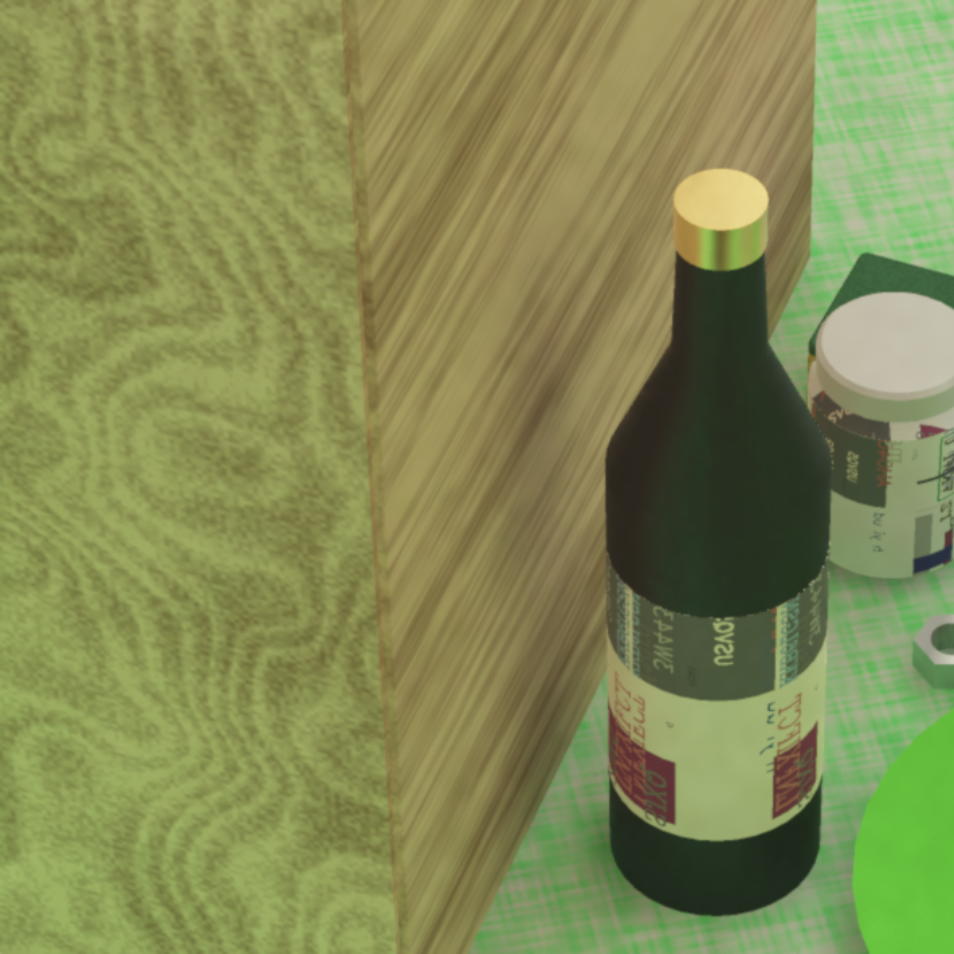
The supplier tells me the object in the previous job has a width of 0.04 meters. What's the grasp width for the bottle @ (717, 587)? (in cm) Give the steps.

Distance: about 163.3 cm
Edges: (605, 542), (829, 542)
Apparent span = 829 - 605 = 224 px
Focal length: about 4870 px
True span = distance * apparent span / focal length = 163.3 * 224 / 4870 = 7.5 cm
